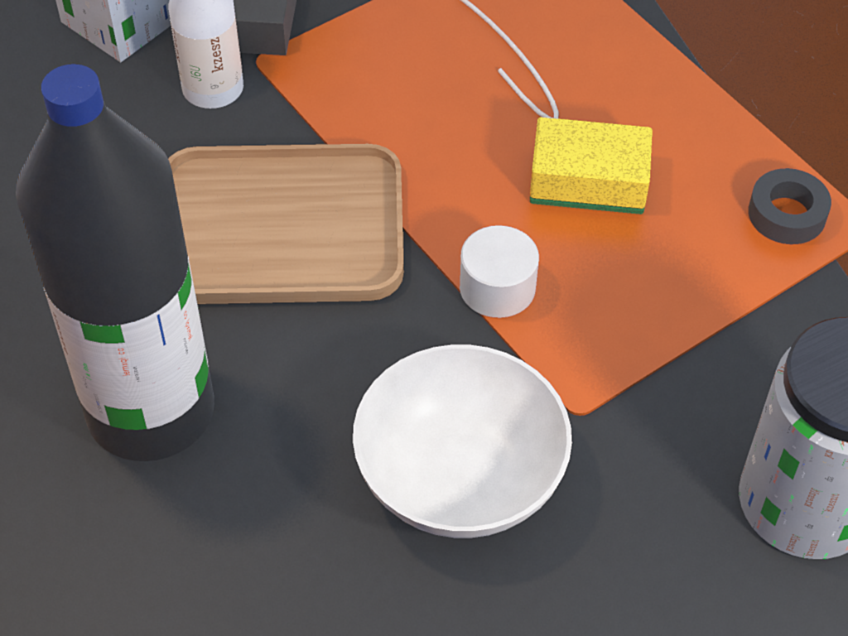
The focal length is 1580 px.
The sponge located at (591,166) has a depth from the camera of 45.6 in.
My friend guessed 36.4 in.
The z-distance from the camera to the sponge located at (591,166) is 45.6 in.
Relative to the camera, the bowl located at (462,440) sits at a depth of 41.8 in.
